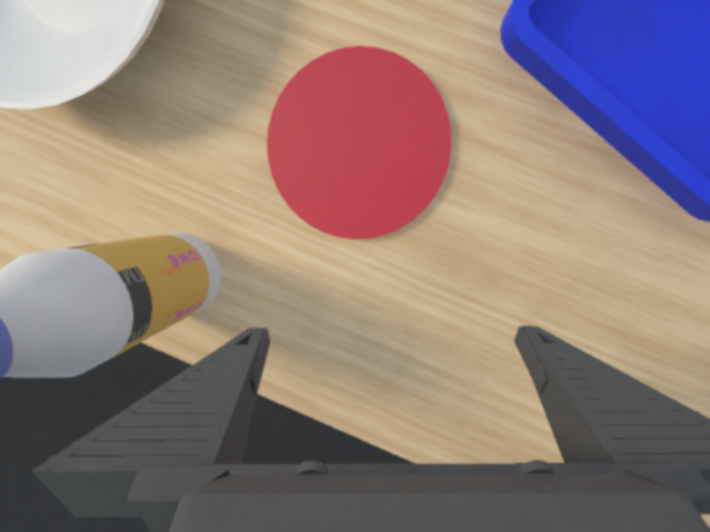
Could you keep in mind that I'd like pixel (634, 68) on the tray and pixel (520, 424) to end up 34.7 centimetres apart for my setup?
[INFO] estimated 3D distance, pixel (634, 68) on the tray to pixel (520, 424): 20.4 centimetres
